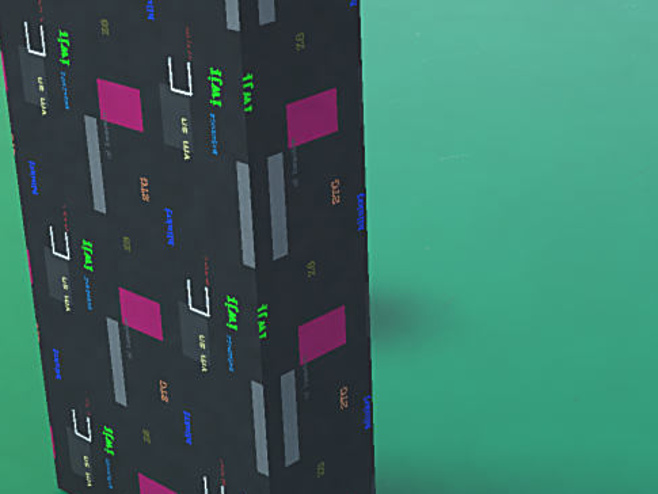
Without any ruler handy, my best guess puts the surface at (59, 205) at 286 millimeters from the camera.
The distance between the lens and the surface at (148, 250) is 361 millimeters.
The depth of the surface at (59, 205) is 382 millimeters.
